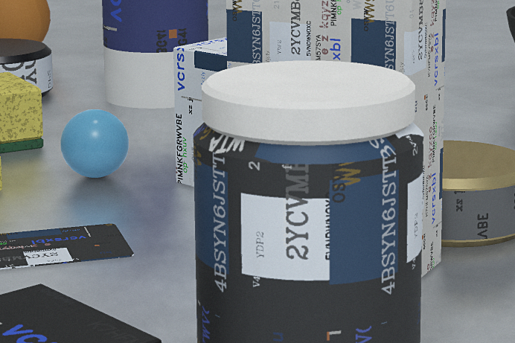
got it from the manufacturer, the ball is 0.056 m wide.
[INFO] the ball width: 0.056 m
